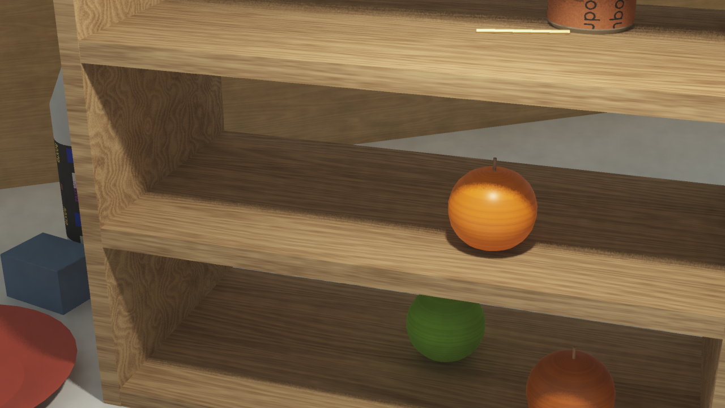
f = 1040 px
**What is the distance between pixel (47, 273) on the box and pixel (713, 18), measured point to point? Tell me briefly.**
26 inches or so.

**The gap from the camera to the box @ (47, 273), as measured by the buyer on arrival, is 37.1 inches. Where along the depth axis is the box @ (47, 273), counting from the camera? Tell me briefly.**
That's given as 37.1 inches.

